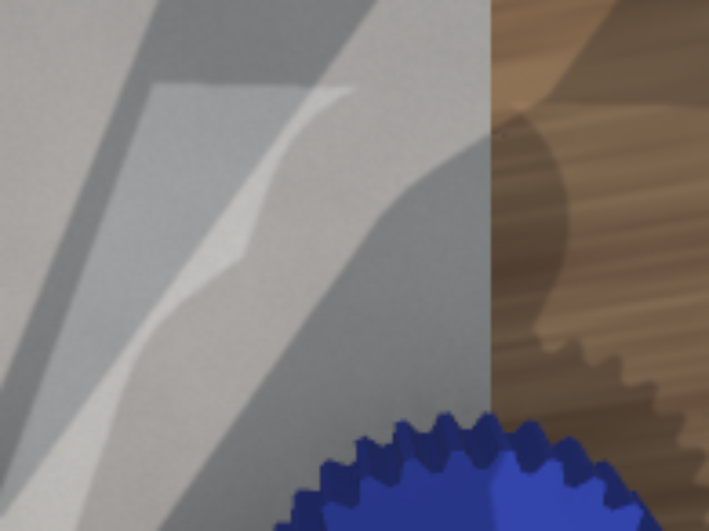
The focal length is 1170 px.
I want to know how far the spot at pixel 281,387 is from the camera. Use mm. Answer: 141 millimetres.
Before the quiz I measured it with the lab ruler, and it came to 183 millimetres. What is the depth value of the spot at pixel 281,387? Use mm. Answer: 183 millimetres.
